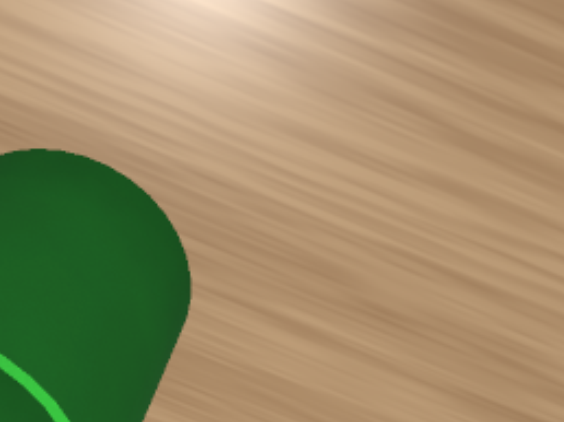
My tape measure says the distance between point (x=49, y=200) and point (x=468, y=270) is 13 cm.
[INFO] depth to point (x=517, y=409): 32 cm.
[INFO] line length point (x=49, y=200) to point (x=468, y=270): 13 cm.
